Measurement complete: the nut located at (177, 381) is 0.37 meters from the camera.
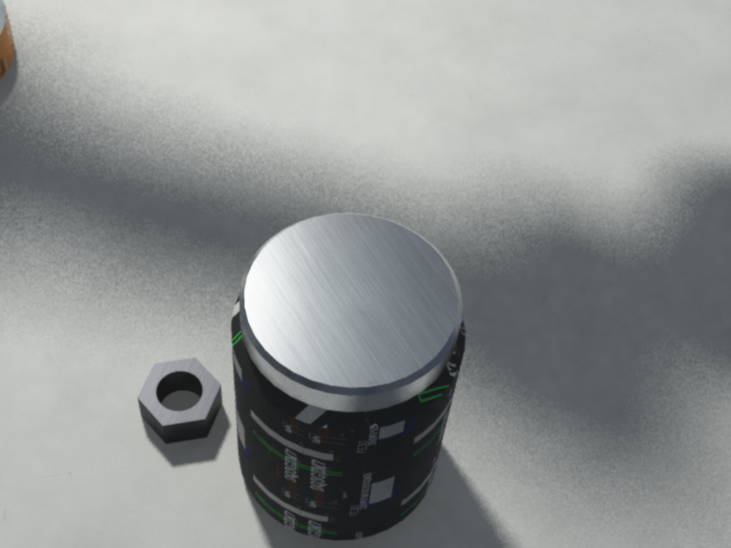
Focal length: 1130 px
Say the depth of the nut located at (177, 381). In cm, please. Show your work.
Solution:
Distance from the camera ≈ 37.0 cm (given)
There's nothing to calculate: the depth is 37.0 cm.
